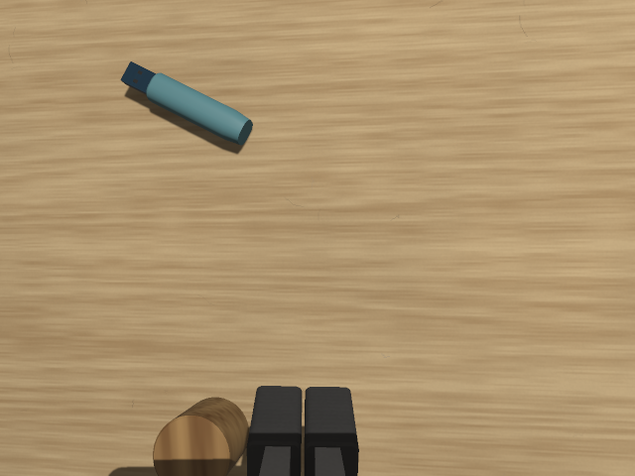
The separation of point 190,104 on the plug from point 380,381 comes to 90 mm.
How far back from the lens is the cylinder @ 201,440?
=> 121 mm
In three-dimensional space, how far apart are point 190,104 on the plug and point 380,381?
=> 90 mm
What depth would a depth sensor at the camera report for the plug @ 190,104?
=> 141 mm
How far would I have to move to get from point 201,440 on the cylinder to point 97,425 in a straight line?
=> 43 mm
